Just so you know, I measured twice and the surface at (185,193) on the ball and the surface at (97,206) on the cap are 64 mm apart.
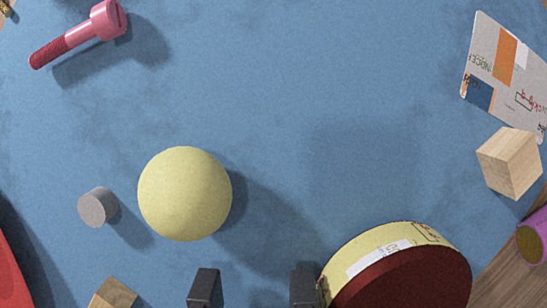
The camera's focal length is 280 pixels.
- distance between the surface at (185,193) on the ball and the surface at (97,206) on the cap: 64 mm
